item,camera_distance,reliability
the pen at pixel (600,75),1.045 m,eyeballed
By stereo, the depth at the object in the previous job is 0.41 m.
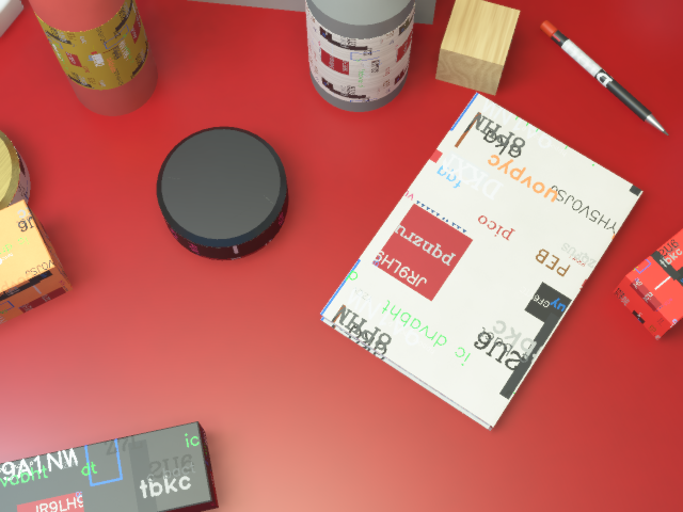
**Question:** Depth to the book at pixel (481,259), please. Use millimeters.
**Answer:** 728 millimetres.

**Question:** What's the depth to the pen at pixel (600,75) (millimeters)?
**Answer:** 779 millimetres.

